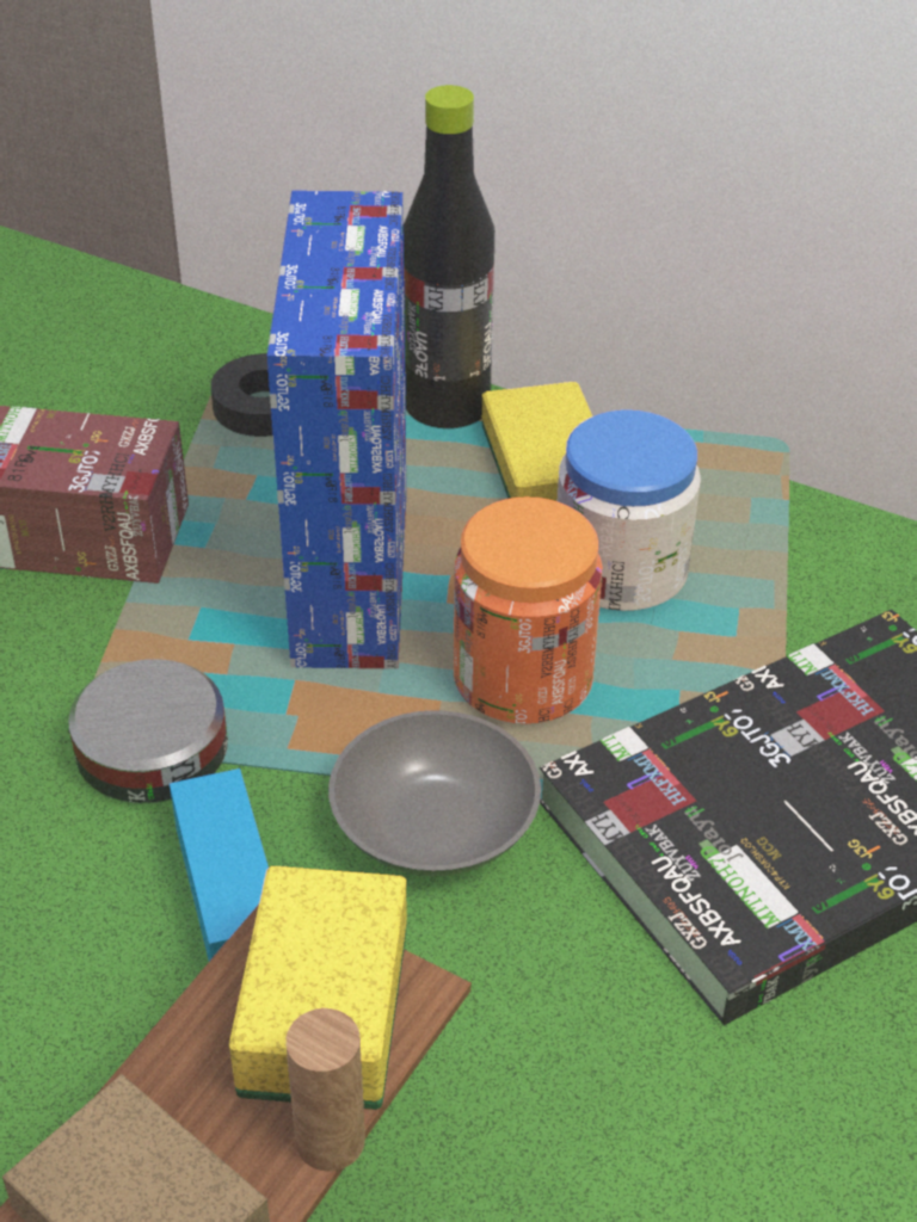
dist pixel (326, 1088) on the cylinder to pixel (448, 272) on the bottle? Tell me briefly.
Approximately 0.604 meters.

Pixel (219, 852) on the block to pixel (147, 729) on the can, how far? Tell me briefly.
Straight line: 0.098 meters.

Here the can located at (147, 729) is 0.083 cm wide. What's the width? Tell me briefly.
I think there's been a mix-up: it looks like 0.083 meters, not 0.083 cm.

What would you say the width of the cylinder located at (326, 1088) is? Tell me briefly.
Somewhere near 0.028 meters.

